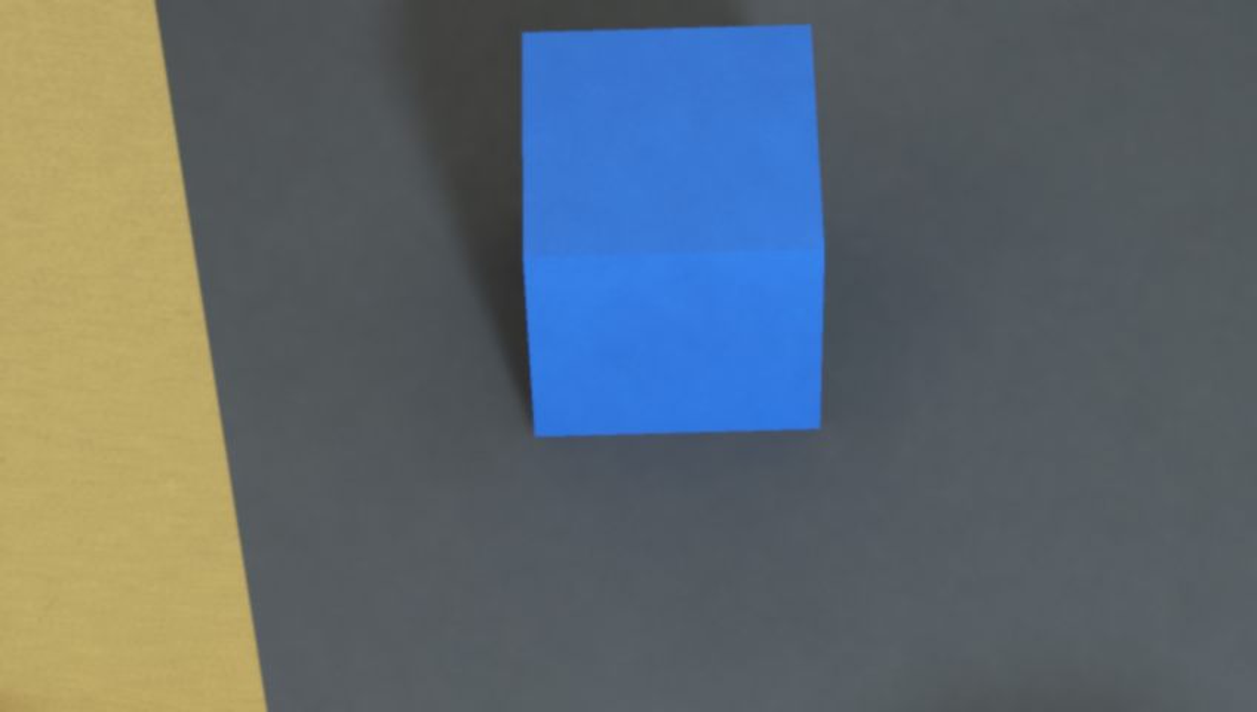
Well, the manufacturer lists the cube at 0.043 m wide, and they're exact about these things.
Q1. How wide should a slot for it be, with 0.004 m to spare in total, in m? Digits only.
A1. 0.047

